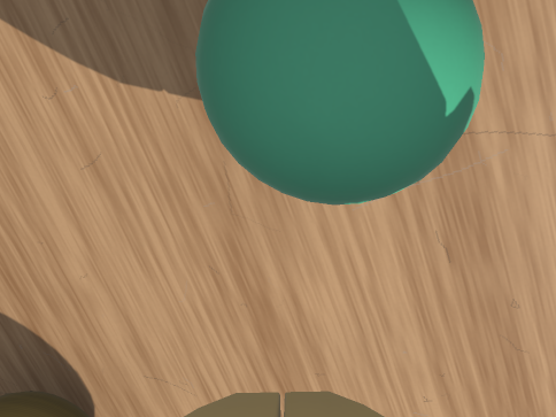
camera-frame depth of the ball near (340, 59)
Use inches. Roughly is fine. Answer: 4
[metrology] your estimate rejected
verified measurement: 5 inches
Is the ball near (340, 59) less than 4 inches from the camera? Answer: Nope.
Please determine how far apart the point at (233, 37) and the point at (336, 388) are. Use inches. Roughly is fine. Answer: 5
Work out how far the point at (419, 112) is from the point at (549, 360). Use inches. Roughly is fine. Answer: 4
